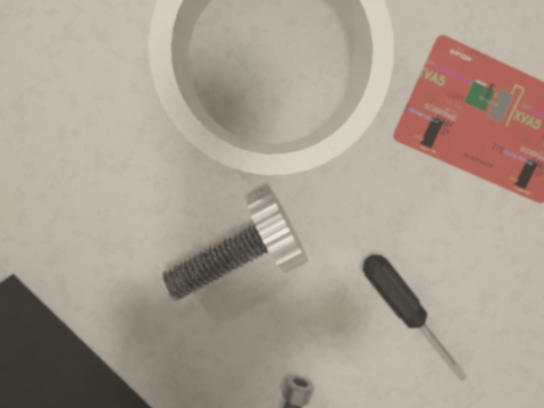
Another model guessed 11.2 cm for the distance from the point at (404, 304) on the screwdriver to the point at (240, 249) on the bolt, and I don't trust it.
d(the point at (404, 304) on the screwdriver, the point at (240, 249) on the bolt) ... 8.6 cm
